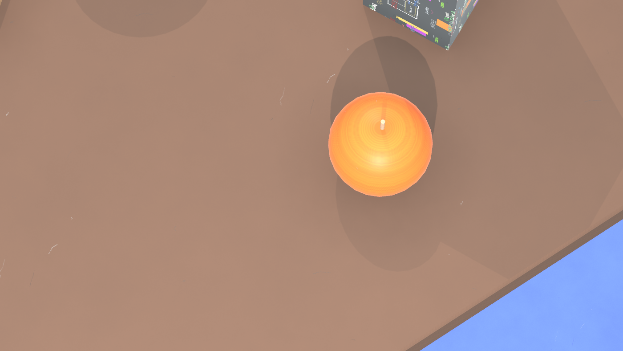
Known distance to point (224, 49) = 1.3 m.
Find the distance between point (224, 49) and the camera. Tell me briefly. Seen from the camera, point (224, 49) lies at a depth of 1.3 m.
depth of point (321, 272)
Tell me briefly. The depth of point (321, 272) is 1.25 m.
